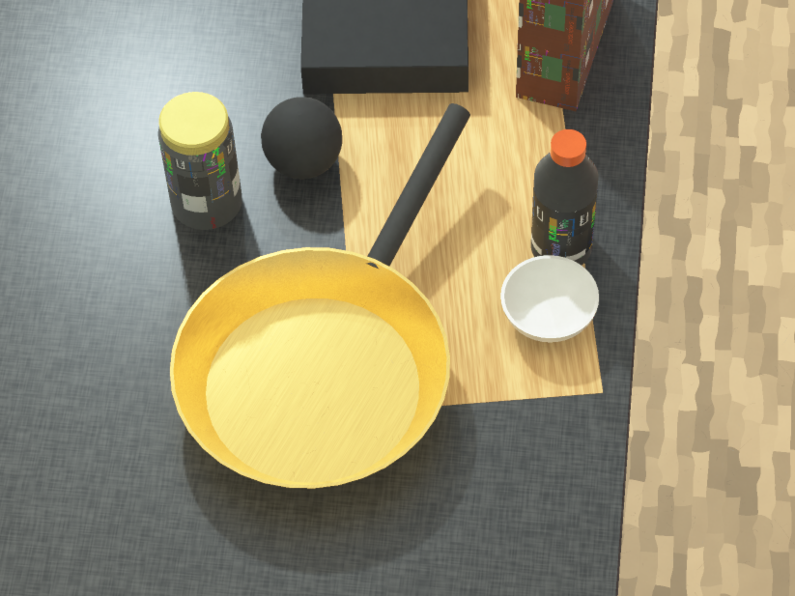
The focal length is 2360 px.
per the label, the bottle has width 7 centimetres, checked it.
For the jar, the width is 8 centimetres.
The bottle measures 7 centimetres across.
